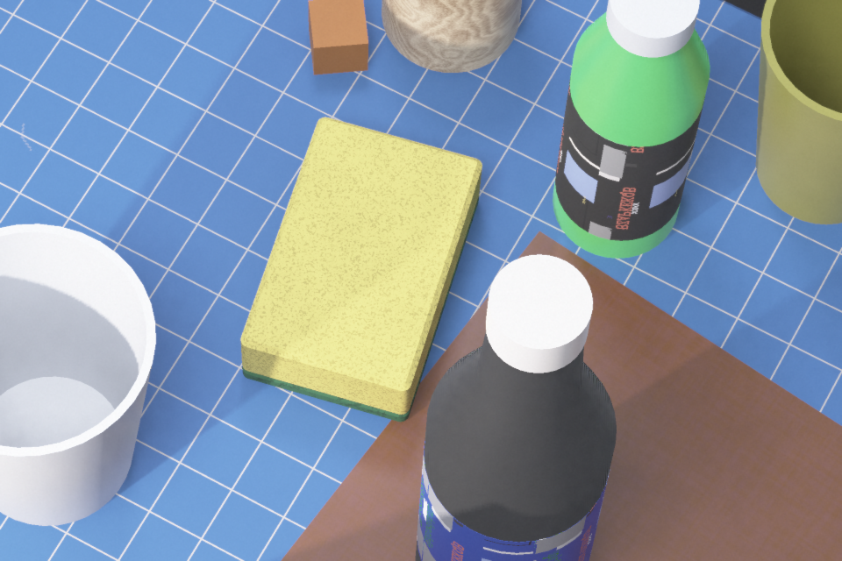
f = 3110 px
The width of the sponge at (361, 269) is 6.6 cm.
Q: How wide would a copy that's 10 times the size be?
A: 66 cm
